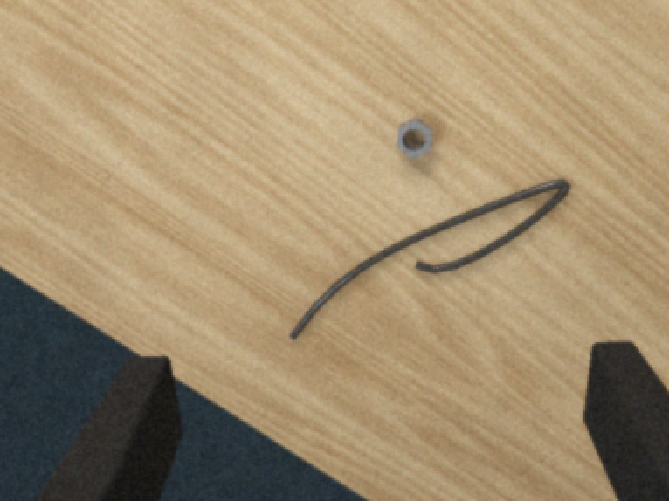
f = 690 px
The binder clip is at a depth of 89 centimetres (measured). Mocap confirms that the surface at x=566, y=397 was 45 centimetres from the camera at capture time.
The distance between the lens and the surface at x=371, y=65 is 37.7 centimetres.
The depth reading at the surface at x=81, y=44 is 40 centimetres.
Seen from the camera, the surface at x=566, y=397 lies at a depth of 45 centimetres.
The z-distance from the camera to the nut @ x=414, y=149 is 38.7 centimetres.
